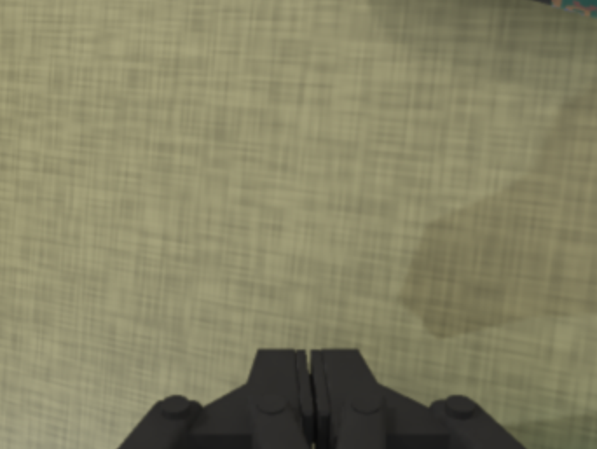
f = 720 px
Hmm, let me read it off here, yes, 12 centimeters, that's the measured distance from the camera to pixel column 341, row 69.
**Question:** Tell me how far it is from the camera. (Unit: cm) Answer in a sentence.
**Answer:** The distance from the camera to pixel column 341, row 69 is 12 centimeters.

